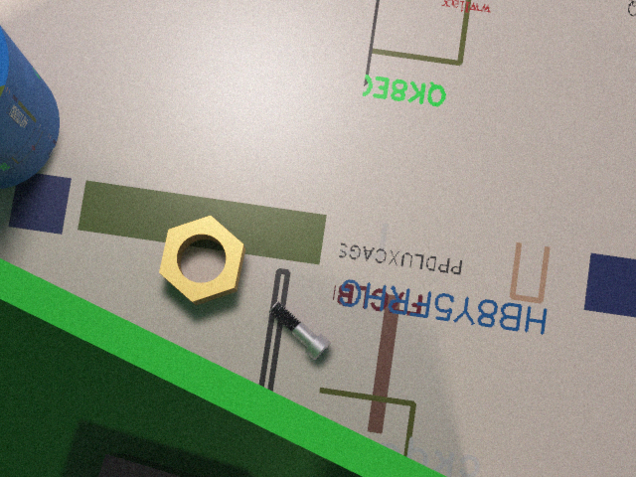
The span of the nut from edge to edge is 5 centimeters.
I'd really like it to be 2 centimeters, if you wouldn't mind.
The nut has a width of 5 centimeters.
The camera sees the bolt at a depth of 72 centimeters.
